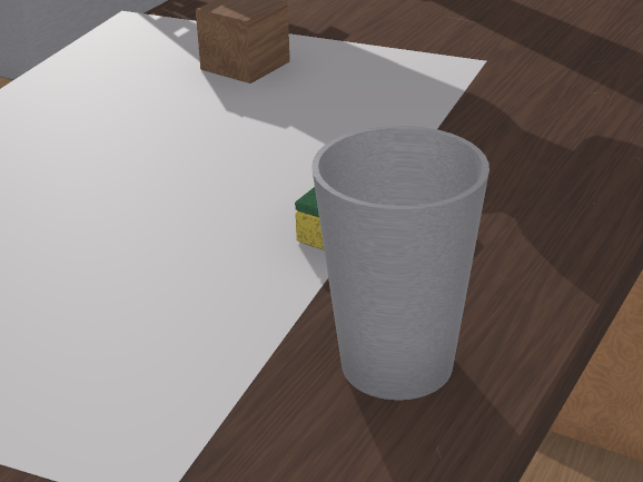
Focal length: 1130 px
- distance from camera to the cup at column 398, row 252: 49 cm.
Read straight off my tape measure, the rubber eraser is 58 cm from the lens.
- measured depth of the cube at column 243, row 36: 85 cm.
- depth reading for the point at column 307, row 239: 67 cm.
